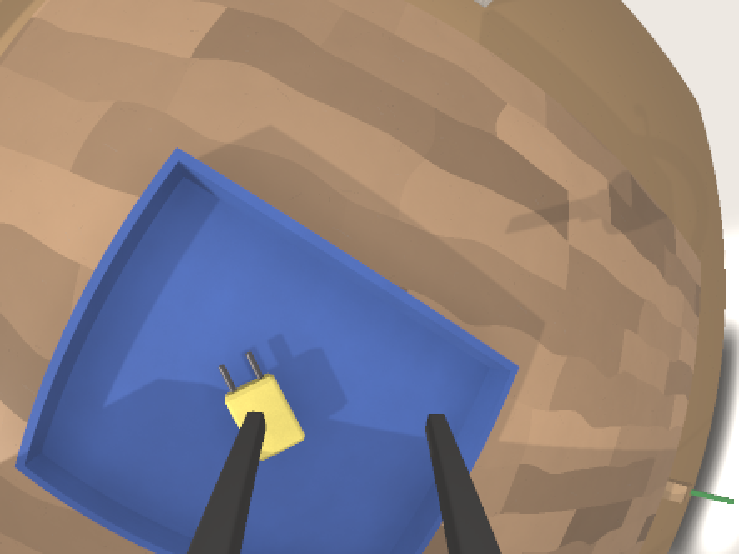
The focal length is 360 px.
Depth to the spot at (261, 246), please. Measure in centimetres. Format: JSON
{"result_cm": 22.5}

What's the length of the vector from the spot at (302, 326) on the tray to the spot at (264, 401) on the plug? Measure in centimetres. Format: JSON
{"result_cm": 5.6}

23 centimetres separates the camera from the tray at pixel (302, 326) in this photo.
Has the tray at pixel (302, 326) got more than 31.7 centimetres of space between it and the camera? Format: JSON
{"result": false}

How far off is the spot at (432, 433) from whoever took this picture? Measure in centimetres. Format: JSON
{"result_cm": 11.7}

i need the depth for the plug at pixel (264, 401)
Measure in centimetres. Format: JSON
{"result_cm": 20}

